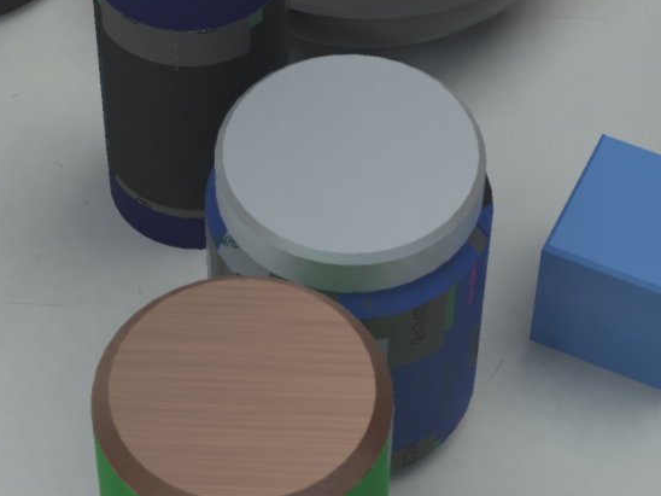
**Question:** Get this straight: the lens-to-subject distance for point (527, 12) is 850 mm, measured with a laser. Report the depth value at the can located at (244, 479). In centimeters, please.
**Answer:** 57.8 cm

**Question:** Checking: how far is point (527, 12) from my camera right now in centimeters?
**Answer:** 85 cm

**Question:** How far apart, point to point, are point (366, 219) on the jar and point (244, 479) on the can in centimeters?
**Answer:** 10.4 cm

